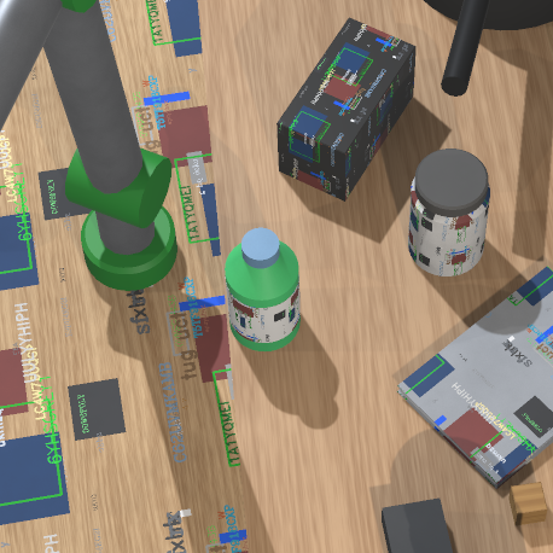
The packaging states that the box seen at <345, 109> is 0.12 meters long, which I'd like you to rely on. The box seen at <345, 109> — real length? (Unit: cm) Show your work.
Real size = 12.0 cm (as stated)
Answer: 12.0 cm
